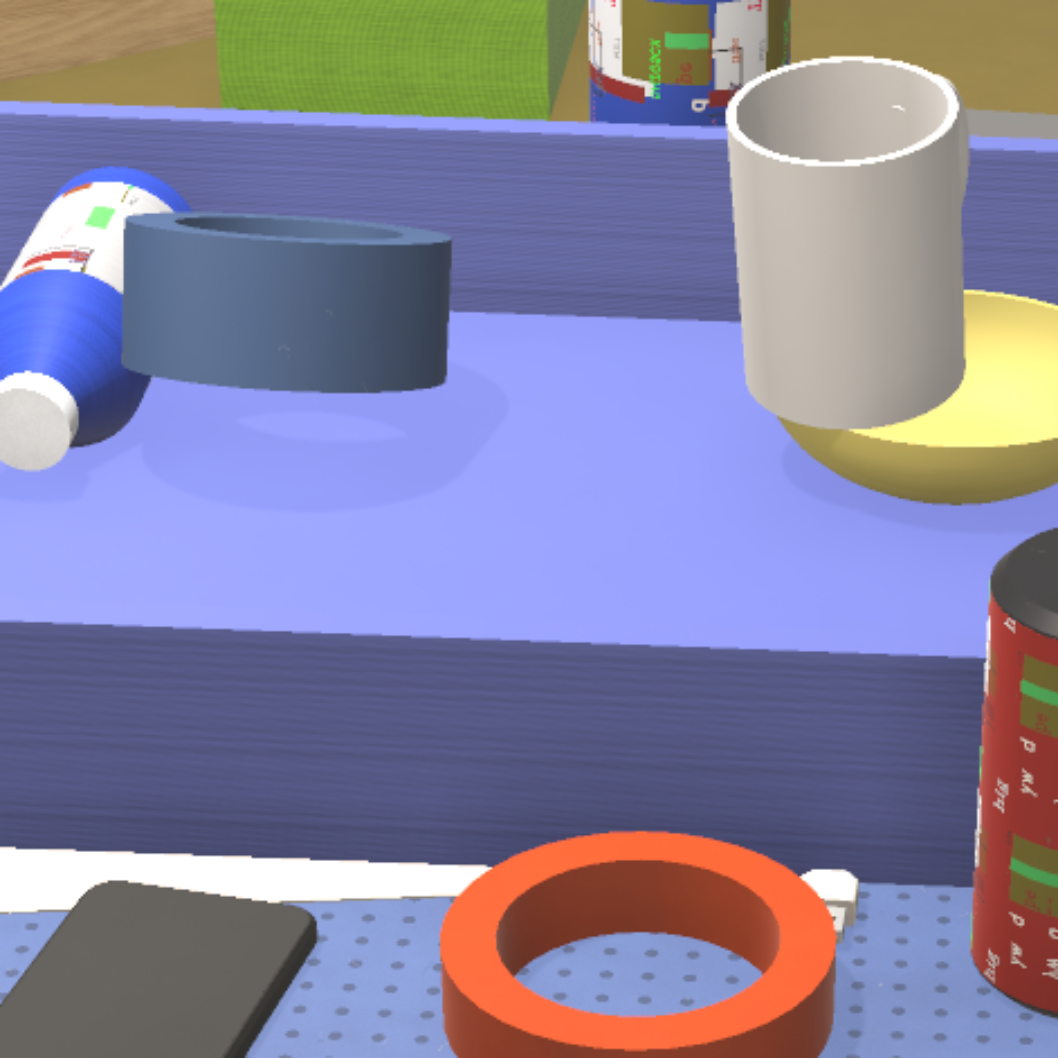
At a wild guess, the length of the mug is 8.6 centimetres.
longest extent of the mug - 12.3 centimetres.
